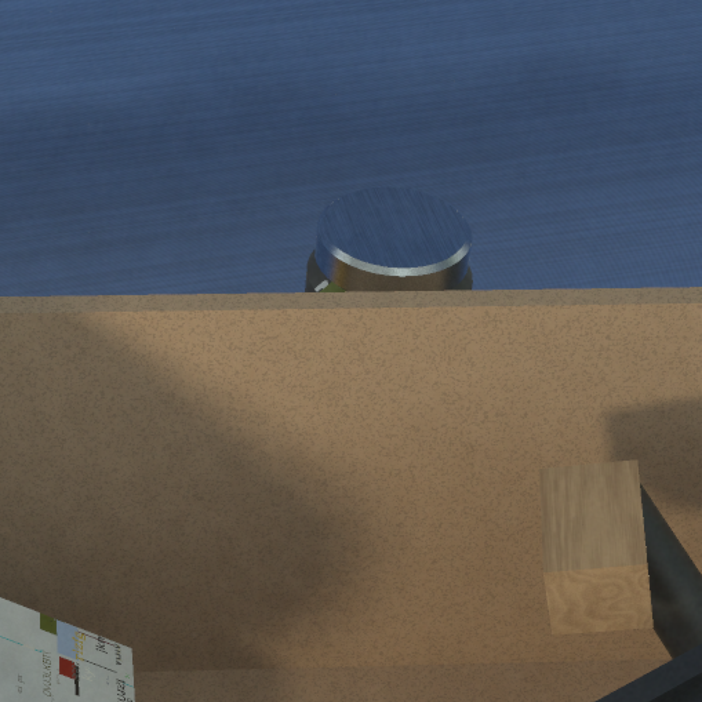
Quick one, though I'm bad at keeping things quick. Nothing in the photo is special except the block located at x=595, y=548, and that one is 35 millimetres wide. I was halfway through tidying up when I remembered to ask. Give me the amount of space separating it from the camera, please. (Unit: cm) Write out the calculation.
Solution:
Real size: about 3.5 cm, as given
Edges: (543, 553), (644, 543)
Size in pixels = sqrt((644 - 543)^2 + (553 - 543)^2) = 101 px
Focal length: about 2010 px
Distance = focal length * real size / size in pixels = 2010 * 3.5 / 101 = 69.7 cm
